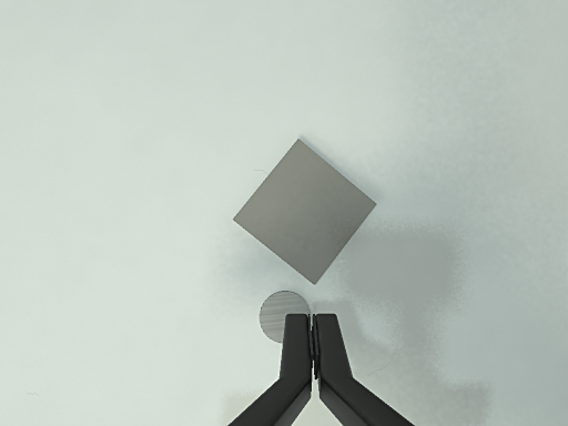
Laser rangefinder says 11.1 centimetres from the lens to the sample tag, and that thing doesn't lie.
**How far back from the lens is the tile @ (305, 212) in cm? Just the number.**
20.1

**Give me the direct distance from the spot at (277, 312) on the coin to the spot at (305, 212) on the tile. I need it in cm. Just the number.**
4.5

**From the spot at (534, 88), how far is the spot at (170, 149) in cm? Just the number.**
17.9

